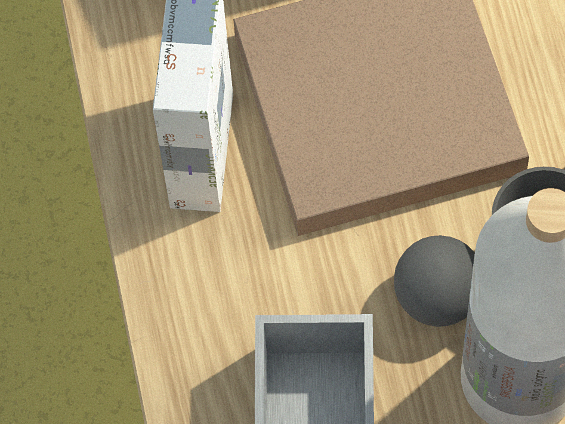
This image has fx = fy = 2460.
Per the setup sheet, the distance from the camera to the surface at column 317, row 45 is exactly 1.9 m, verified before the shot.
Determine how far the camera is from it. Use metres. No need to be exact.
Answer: 1.9 m
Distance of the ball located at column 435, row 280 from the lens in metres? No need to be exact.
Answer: 1.8 m
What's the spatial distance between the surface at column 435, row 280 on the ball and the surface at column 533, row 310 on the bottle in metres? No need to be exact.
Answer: 0.2 m
